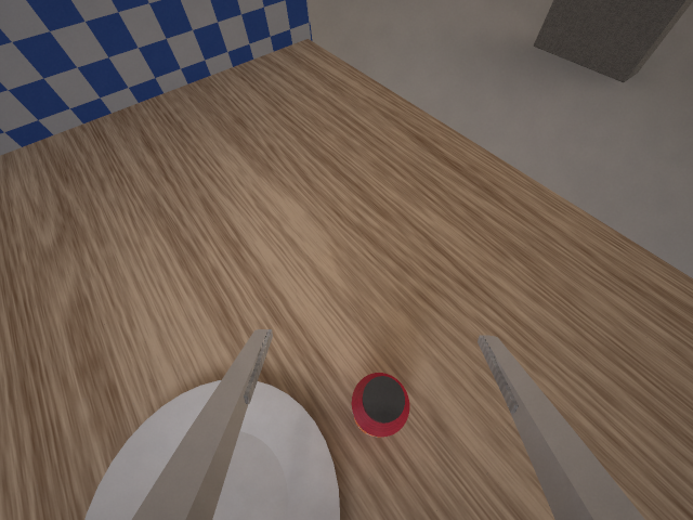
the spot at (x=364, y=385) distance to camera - 23 cm
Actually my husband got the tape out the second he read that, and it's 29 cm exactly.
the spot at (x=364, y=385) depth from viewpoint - 29 cm
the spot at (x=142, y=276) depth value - 49 cm
